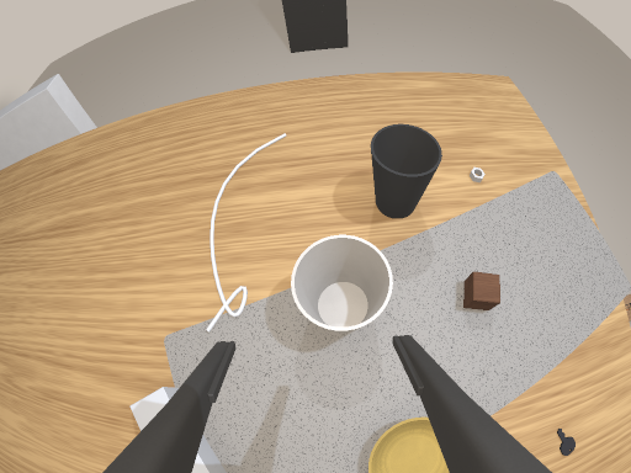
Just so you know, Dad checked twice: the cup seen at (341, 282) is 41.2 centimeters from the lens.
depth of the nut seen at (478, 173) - 47.5 centimeters
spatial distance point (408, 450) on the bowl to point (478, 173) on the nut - 43.8 centimeters
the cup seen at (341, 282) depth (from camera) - 41.2 centimeters
